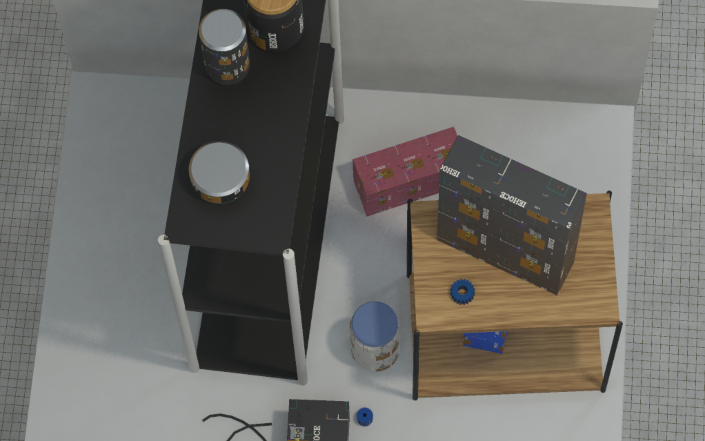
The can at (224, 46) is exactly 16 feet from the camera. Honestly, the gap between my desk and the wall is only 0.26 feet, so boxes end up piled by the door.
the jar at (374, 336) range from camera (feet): 18
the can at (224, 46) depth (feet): 16
